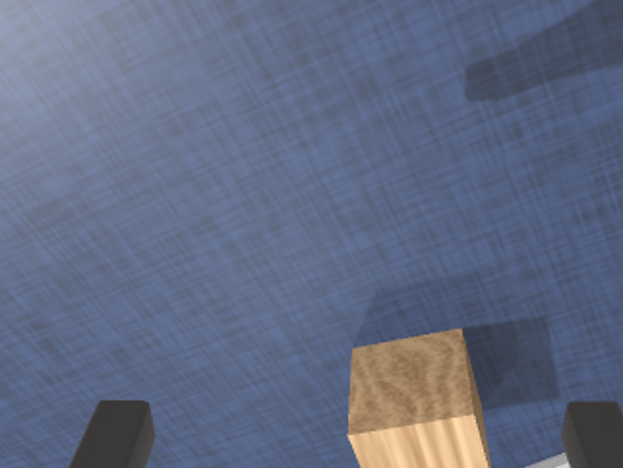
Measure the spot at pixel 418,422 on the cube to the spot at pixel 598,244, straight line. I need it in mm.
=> 82
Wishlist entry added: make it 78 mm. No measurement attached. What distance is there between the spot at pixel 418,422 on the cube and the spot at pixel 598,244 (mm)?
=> 82
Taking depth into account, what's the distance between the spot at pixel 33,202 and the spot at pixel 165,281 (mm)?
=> 49
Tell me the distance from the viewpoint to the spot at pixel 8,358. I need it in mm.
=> 273
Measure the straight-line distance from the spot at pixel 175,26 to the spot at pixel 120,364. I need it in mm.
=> 133
